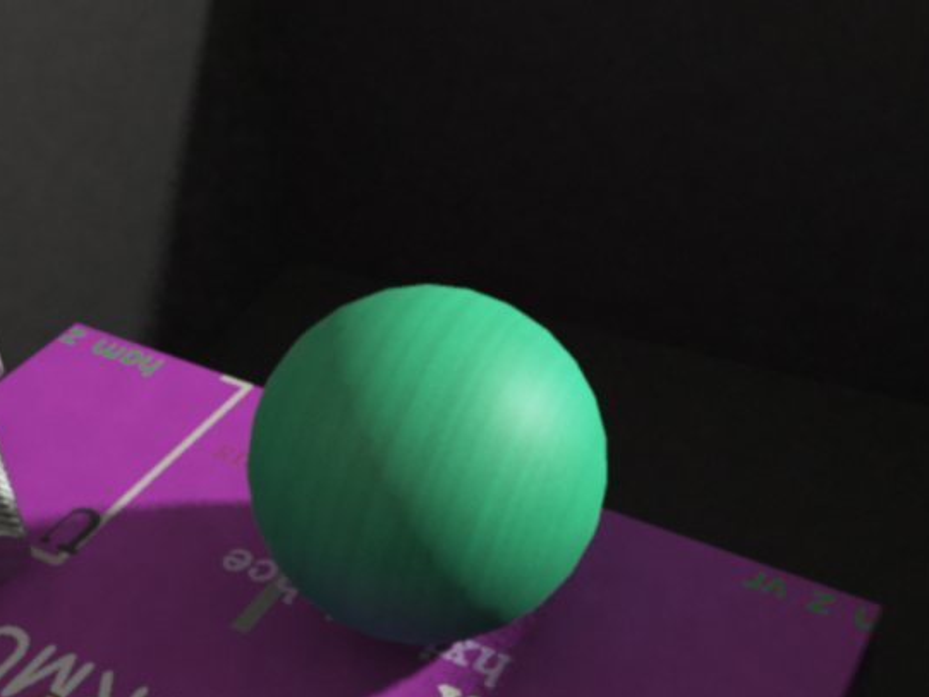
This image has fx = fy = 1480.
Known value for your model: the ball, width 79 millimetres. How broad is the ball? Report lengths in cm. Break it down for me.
Actual size = 7.9 cm (given)
No estimate is needed, so the answer is 7.9 cm.
